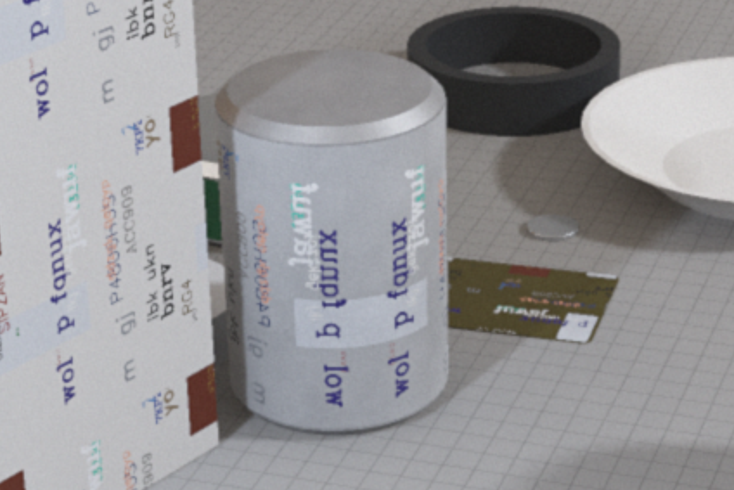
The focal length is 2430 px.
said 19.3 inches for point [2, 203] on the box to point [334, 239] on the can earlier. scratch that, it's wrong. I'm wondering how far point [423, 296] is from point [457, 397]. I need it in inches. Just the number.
1.9
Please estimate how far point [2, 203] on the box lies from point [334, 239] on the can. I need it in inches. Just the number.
4.7
